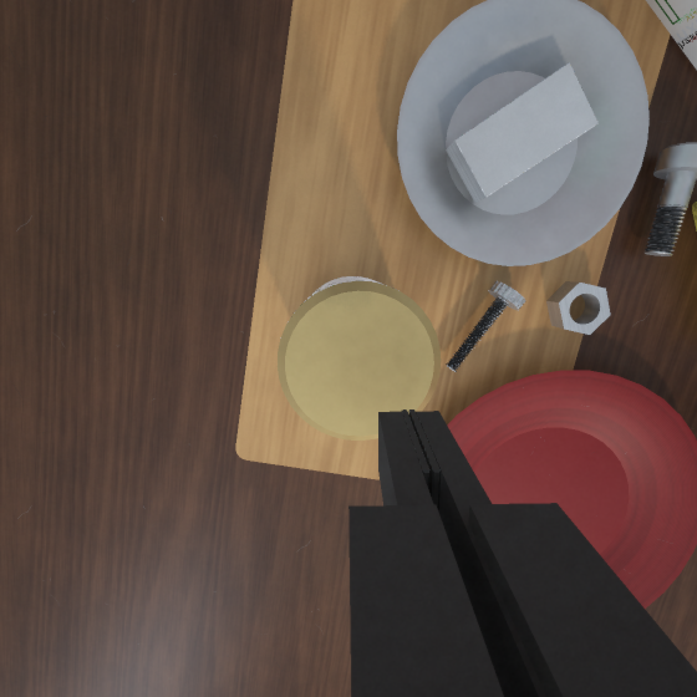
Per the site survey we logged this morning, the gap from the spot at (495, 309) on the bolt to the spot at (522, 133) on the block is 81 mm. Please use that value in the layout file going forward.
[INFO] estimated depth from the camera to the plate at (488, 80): 193 mm.
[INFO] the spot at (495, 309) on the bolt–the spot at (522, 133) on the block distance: 81 mm.
